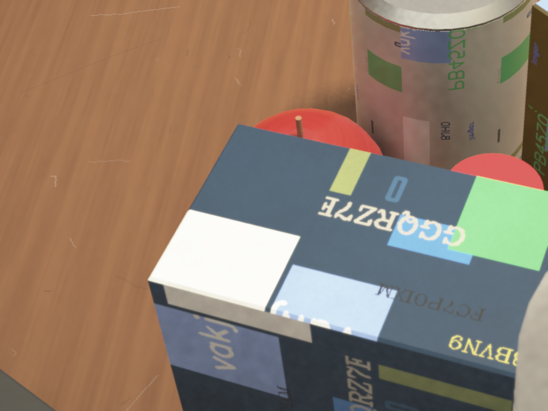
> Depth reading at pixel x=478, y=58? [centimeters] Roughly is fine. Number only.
49
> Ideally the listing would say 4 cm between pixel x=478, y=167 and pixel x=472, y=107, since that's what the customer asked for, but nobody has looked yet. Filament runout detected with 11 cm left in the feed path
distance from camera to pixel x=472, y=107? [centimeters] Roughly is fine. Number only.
51
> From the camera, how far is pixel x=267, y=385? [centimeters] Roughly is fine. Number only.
35
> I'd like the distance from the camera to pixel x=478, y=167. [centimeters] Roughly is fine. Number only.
39
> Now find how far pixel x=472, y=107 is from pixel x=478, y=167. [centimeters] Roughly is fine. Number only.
12
